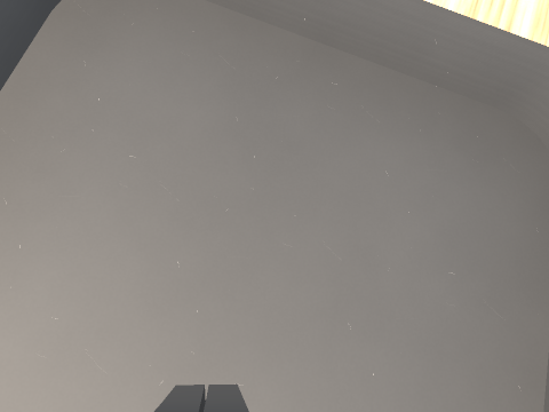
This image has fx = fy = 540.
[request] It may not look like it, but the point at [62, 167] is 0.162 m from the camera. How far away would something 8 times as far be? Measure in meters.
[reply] Going by the figure you gave, it's 1.296 m.
